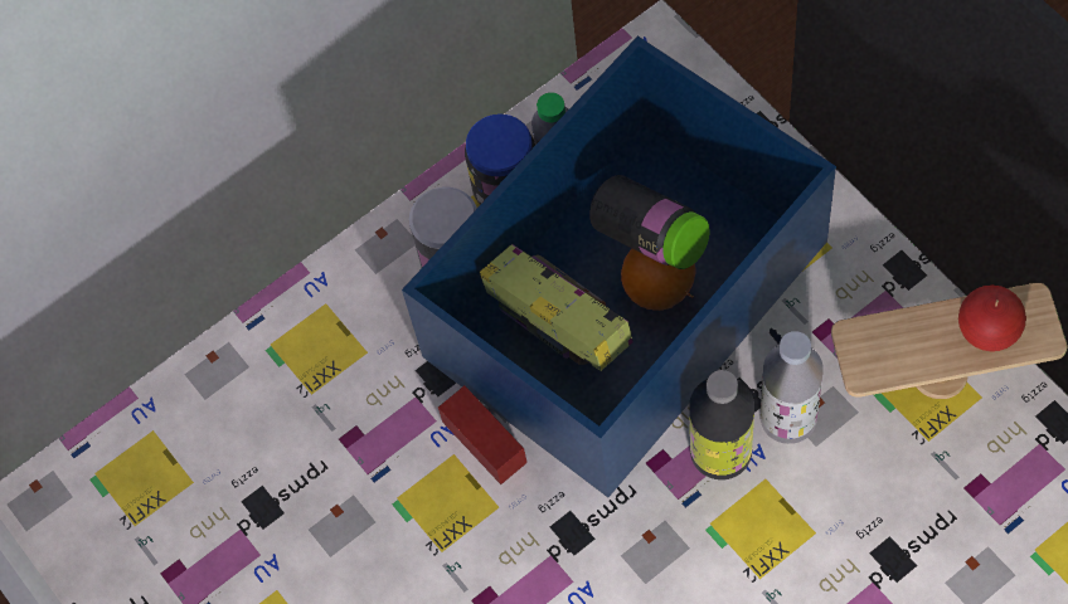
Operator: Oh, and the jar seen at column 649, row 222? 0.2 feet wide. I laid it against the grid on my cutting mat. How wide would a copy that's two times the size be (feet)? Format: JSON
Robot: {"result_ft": 0.4}
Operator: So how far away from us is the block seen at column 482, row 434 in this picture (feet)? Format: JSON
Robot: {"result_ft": 6.8}
